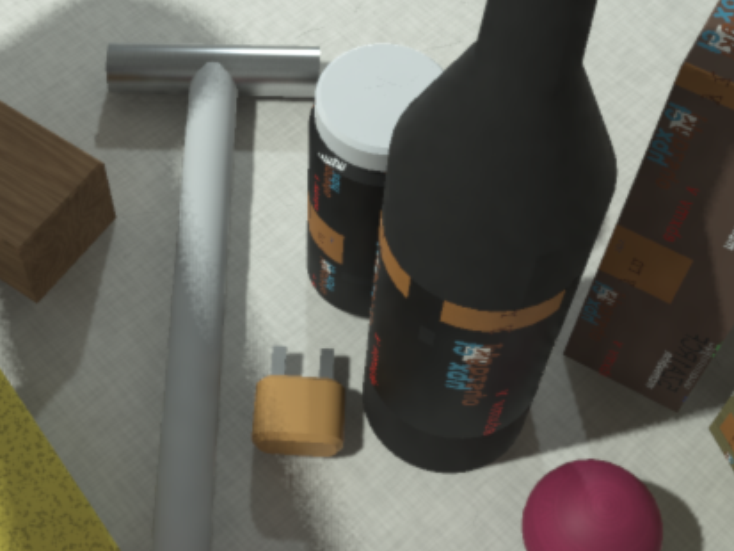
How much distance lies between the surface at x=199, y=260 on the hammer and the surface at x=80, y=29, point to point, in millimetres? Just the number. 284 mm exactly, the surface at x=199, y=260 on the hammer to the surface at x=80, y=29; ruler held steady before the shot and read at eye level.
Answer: 284
